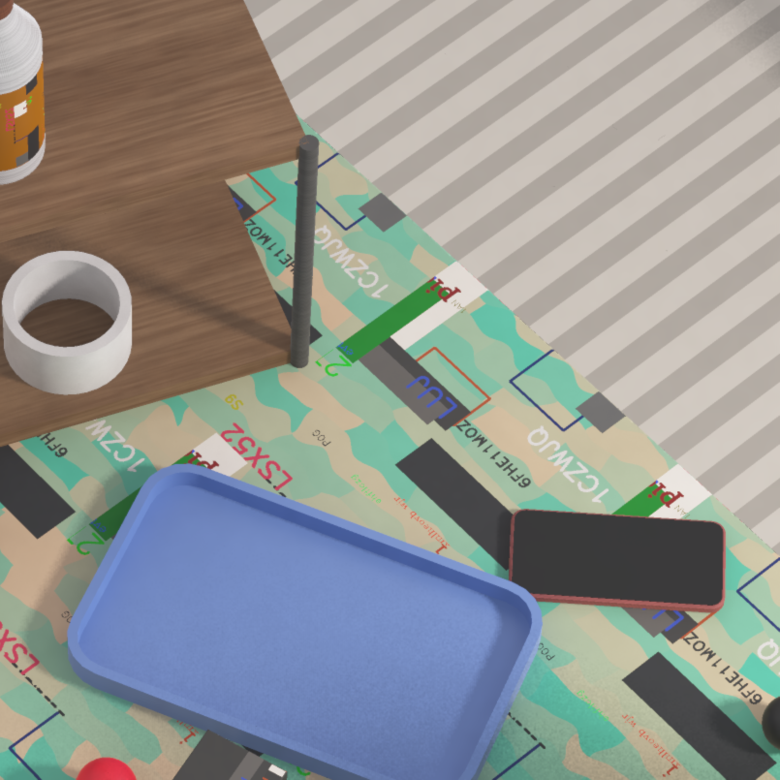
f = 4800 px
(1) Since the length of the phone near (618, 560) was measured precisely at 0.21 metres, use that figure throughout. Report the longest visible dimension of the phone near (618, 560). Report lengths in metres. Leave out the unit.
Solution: 0.21
